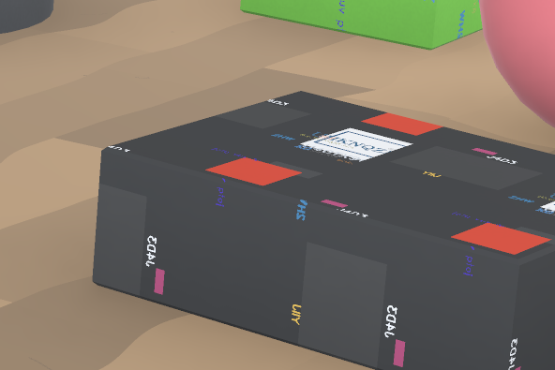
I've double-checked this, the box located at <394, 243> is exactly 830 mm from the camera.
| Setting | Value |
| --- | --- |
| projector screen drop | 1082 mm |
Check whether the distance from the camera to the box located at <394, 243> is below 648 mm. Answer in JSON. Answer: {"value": false}
